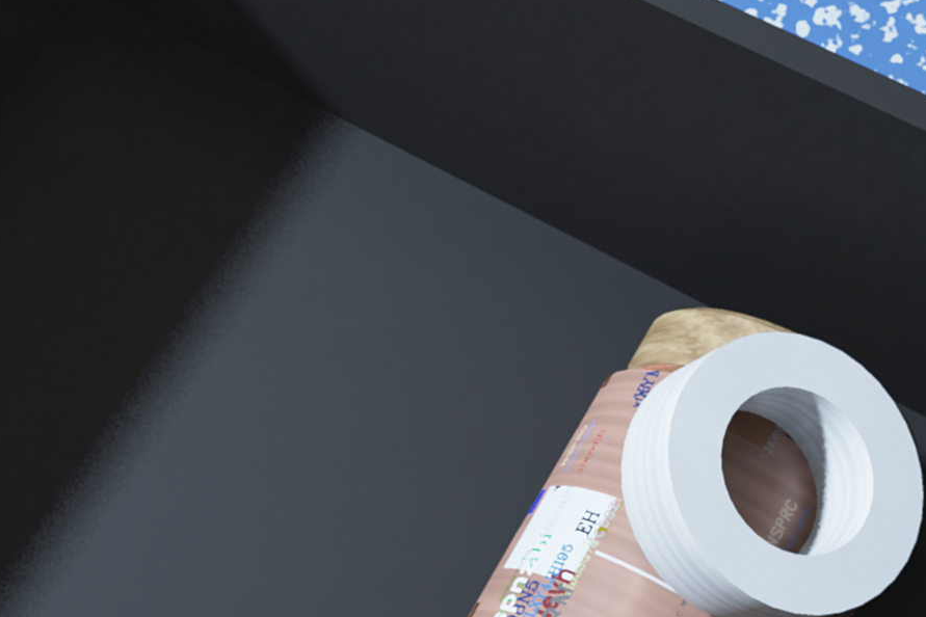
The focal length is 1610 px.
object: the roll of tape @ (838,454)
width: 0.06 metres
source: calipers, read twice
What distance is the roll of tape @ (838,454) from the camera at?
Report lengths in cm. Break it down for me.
Actual size = 6.0 cm (your figure)
Opposite edges: (642, 550), (903, 419)
Size in pixels = √((903 − 642)² + (550 − 419)²) = 292 px
Distance from the camera = focal length × actual size / size in pixels = 1610 × 6.0 / 292 = 33.1 cm
